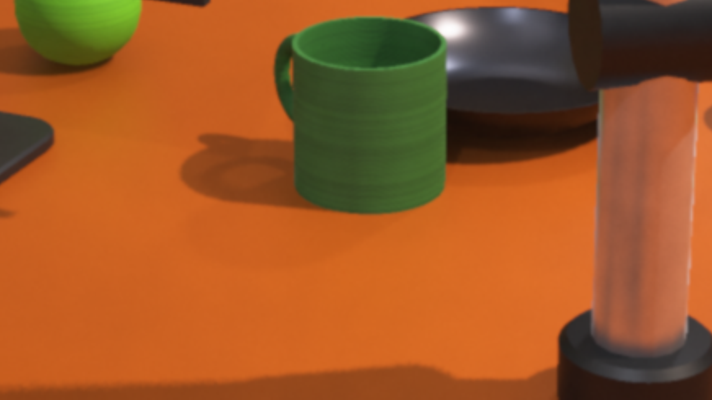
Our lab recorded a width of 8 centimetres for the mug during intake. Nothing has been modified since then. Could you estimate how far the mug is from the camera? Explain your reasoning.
Actual size ~ 8.0 cm (given)
Edges: (288, 115), (445, 115)
Apparent size = 445 - 288 = 157 px
Focal length ~ 2210 px
Distance = focal length * actual size / apparent size = 2210 * 8.0 / 157 = 112.6 cm
